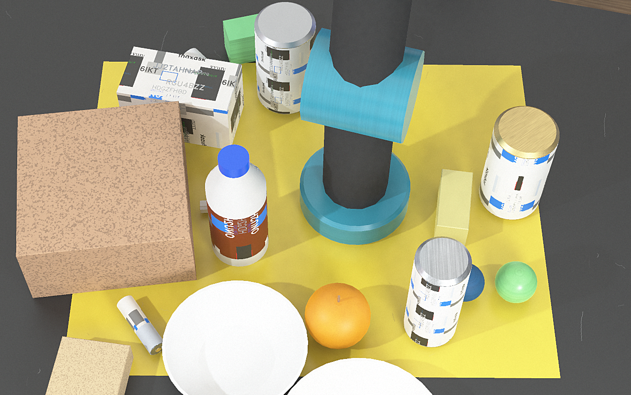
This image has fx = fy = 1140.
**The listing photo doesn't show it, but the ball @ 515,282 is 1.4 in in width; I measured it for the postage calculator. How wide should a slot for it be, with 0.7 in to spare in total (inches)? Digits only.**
2.1

